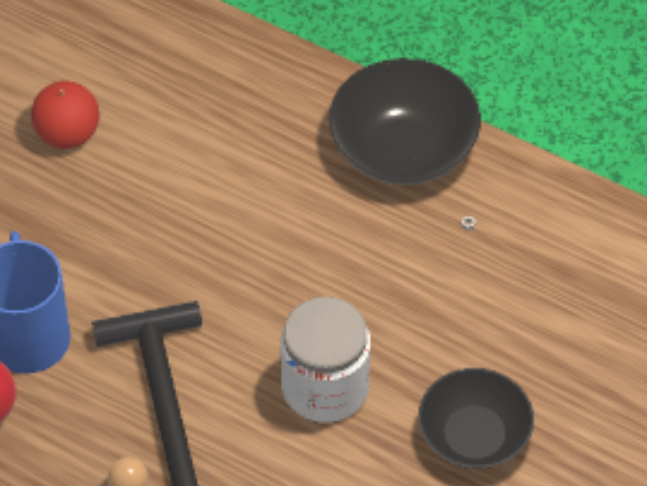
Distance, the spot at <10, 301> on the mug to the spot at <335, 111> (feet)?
around 1.3 feet
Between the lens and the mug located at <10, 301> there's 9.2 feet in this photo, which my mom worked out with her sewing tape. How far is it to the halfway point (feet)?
4.6 feet
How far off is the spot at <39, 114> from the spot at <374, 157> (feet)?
around 1.2 feet
